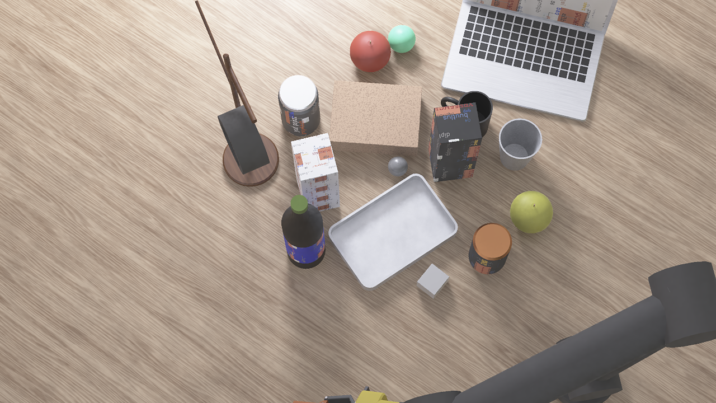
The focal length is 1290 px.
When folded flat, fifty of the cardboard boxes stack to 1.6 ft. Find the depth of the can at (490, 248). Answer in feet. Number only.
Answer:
7.9
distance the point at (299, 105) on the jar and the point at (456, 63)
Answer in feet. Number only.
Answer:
1.2
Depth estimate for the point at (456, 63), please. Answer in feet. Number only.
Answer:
8.7
